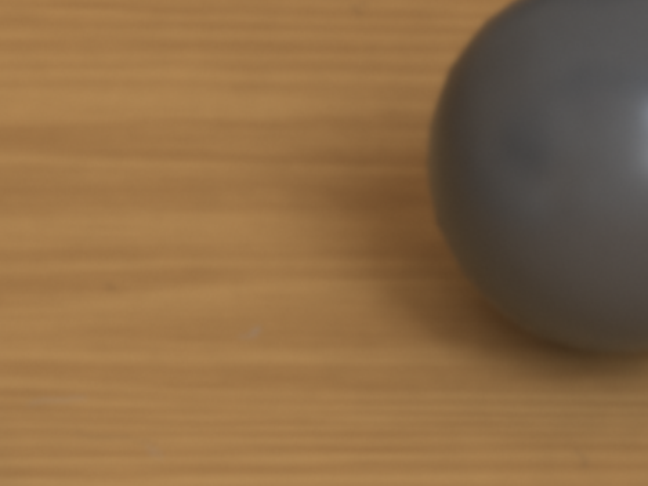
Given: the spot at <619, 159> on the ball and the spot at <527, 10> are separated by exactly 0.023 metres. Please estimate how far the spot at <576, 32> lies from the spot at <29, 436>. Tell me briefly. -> It comes to 0.075 metres.
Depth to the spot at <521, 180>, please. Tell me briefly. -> The camera is 0.522 metres from the spot at <521, 180>.
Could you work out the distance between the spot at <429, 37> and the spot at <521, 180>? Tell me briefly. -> 0.082 metres
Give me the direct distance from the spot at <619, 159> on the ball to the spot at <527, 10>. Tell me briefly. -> It's 0.023 metres, as stated.
